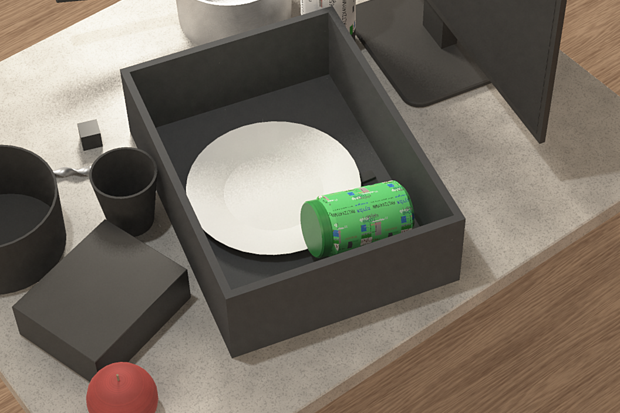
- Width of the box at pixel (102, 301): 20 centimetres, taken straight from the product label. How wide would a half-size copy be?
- 10 centimetres
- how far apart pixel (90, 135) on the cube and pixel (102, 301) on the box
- roughly 34 centimetres
